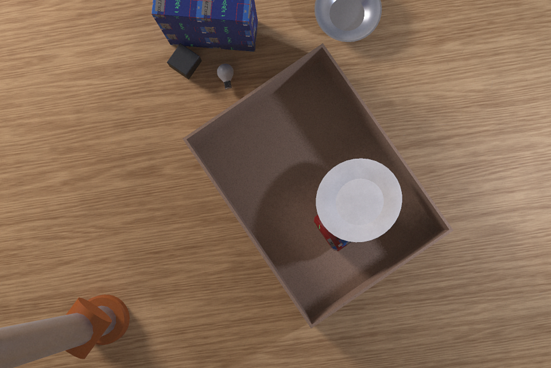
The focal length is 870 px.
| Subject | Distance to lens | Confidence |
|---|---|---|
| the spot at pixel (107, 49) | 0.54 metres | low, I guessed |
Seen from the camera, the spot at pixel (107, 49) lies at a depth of 1.67 metres.
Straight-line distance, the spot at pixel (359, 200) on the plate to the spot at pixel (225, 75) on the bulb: 0.34 metres.
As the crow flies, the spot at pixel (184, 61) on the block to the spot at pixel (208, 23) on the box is 0.16 metres.
